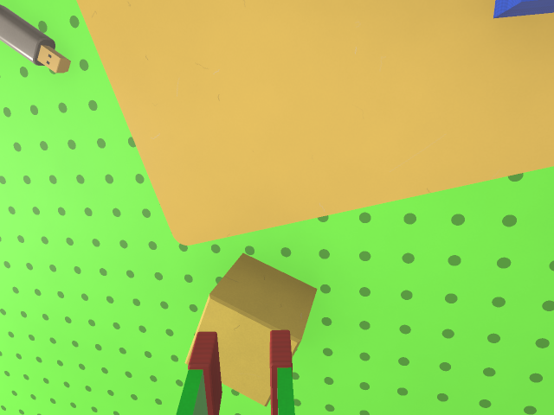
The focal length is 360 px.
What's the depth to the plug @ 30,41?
0.174 m
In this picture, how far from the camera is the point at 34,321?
0.257 m
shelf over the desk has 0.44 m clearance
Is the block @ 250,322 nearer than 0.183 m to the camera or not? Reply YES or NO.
YES
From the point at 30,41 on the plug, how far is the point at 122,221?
0.1 m
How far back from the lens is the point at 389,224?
0.166 m
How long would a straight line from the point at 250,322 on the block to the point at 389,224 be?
0.077 m
